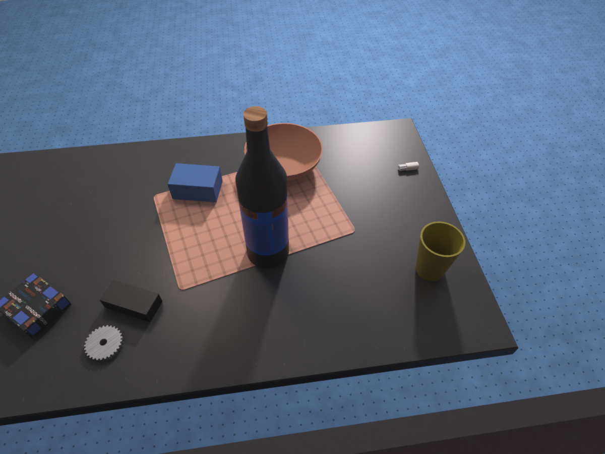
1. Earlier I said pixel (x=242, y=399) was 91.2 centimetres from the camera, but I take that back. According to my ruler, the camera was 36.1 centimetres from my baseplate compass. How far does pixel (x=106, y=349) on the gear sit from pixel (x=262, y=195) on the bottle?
About 33.8 centimetres, straight-line.
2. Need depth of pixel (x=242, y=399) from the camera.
122.7 centimetres, roughly.
